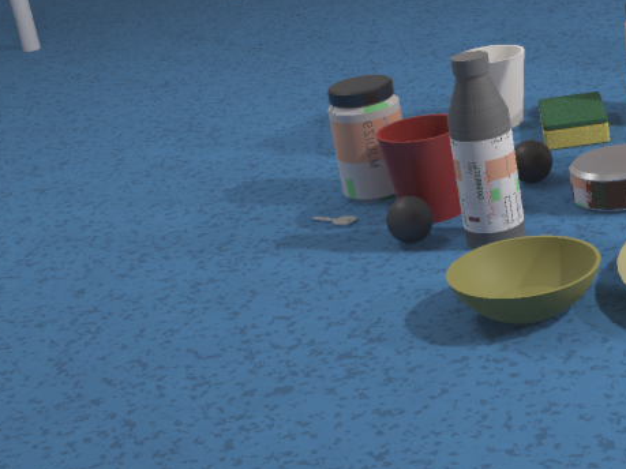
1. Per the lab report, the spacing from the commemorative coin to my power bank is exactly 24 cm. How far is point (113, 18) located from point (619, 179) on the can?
150.5 cm.
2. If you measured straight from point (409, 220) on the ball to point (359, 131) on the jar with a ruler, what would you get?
14.1 cm.
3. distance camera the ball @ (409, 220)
111.3 cm.
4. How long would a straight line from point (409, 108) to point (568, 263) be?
57.5 cm.
